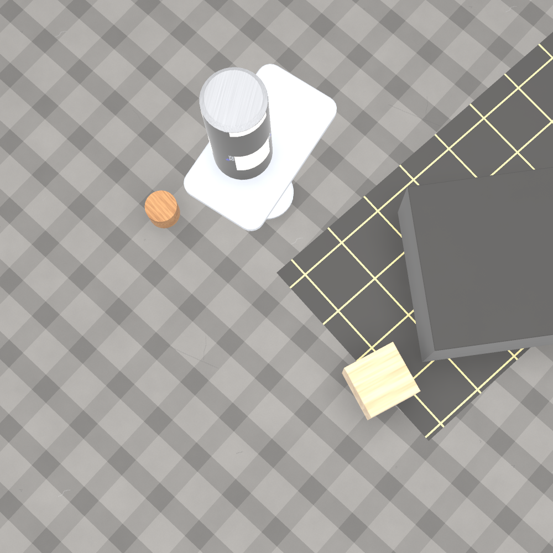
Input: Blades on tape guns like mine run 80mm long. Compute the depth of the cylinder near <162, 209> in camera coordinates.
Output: The cylinder near <162, 209> sits about 1018mm away.
